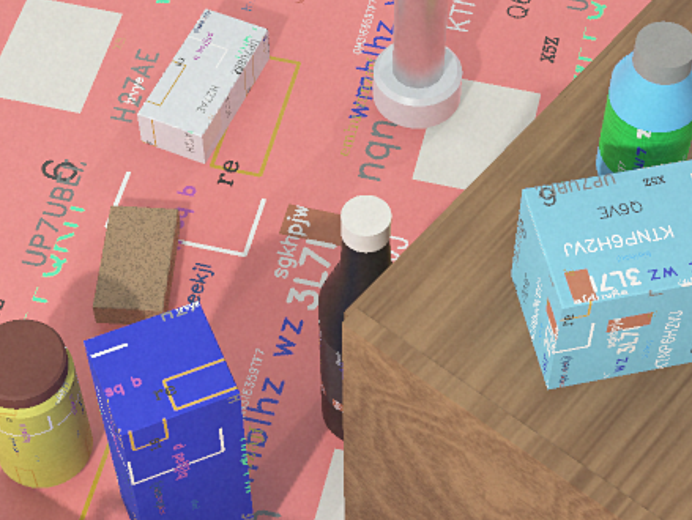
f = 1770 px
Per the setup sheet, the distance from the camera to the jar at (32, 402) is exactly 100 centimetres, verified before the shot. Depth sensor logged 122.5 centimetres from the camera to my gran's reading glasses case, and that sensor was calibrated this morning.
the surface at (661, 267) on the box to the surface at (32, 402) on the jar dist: 41.3 centimetres
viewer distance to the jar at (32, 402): 100 centimetres
